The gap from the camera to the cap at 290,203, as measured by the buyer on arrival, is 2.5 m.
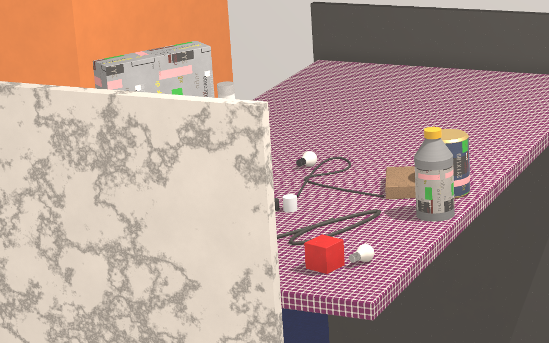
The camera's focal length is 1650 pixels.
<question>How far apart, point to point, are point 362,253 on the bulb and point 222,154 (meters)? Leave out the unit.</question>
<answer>0.5</answer>
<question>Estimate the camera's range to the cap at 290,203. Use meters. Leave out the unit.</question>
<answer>2.5</answer>
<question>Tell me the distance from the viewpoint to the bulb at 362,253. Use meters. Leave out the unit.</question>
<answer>2.3</answer>
